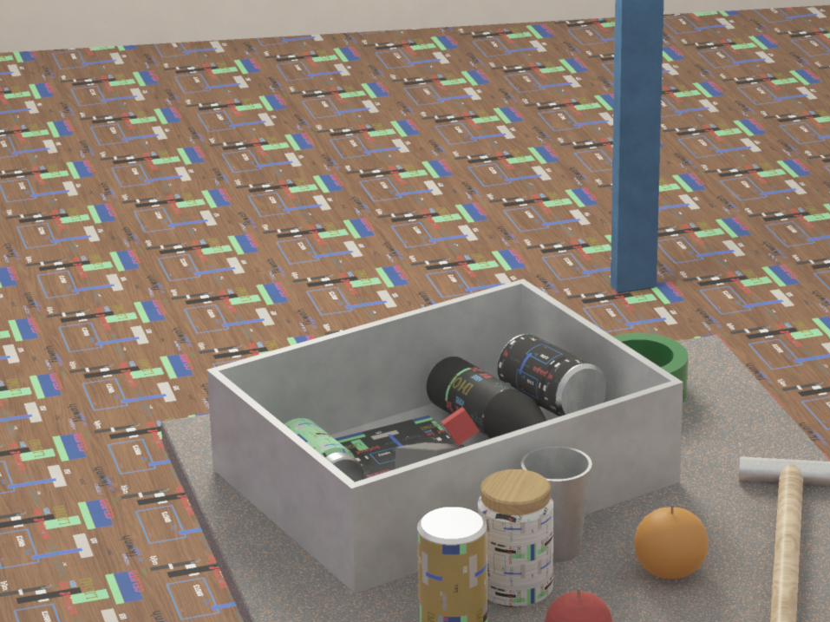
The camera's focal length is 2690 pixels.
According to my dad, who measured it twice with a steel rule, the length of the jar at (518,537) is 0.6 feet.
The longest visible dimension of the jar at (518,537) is 0.6 feet.
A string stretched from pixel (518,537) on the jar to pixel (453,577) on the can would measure 0.4 feet.
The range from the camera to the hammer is 12.1 feet.
